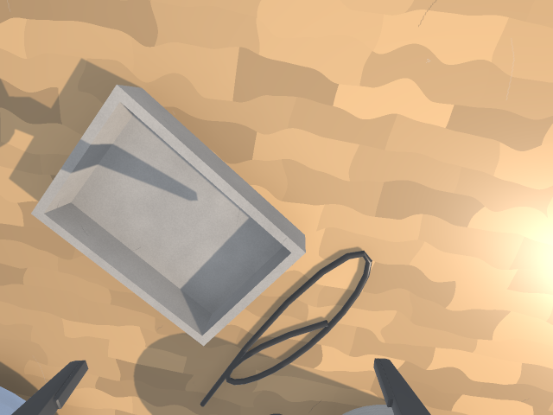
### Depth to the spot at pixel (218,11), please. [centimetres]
13.9 cm

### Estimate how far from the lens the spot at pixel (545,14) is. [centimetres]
13 cm

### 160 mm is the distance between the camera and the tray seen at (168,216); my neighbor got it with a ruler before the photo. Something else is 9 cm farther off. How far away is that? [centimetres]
25 cm

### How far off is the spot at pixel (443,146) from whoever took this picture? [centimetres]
14.1 cm

